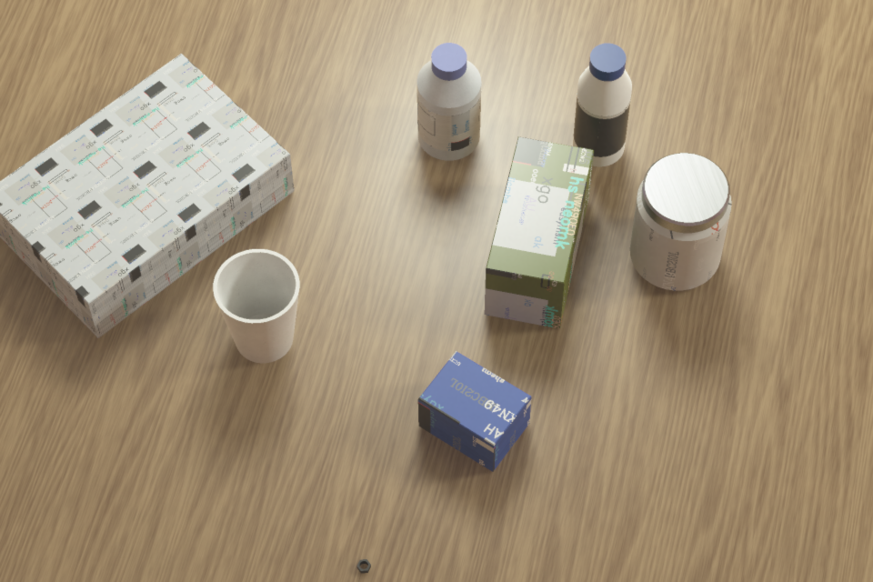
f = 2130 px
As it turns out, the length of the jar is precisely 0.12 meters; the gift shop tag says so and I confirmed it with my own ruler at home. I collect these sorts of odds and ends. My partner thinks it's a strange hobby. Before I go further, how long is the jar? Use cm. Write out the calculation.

Actual span = 12.0 cm (from the question)
No estimate is needed, so the answer is 12.0 cm.
